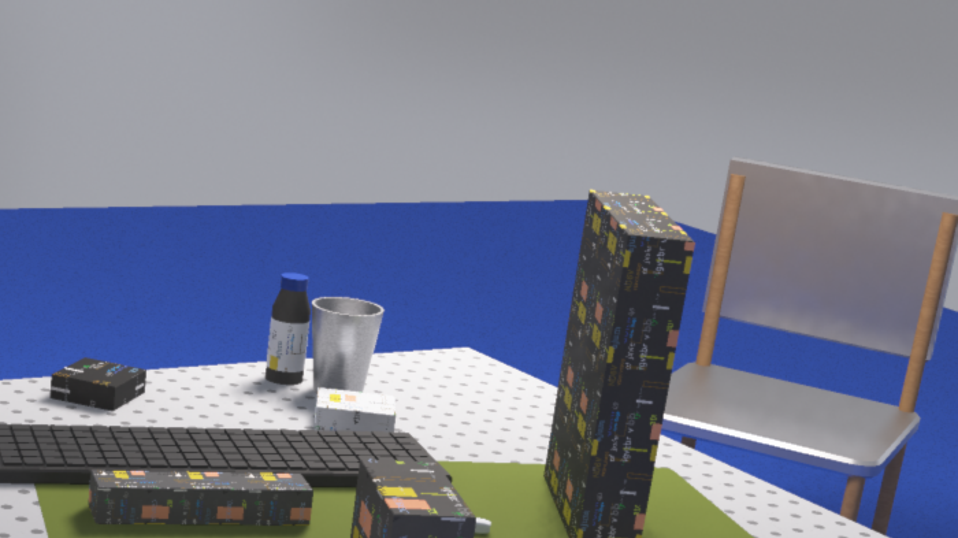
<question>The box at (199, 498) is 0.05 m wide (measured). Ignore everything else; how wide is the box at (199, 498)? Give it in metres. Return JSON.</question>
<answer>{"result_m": 0.05}</answer>
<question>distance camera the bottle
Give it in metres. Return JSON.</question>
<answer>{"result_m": 2.24}</answer>
